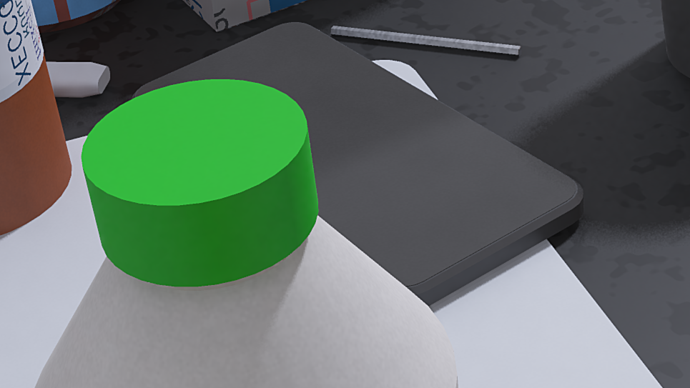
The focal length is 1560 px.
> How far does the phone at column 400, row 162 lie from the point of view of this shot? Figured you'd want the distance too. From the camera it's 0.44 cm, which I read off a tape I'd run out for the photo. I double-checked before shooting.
About 0.437m, going by the photo. Is 0.44 cm a typo?
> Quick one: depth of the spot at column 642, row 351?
I'd say 0.376m.
